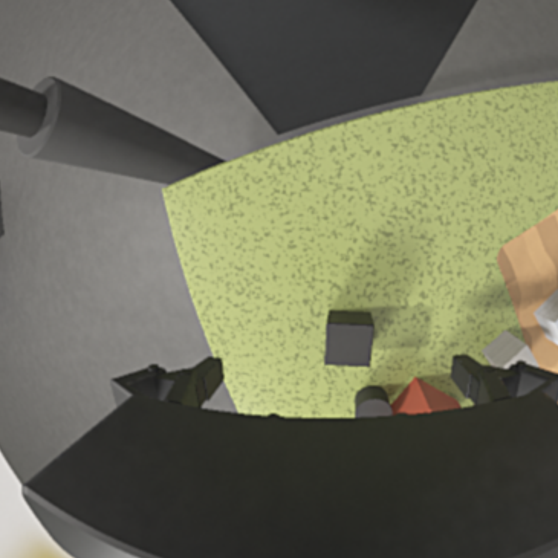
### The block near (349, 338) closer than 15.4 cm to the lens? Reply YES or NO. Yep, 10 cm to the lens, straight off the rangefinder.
YES

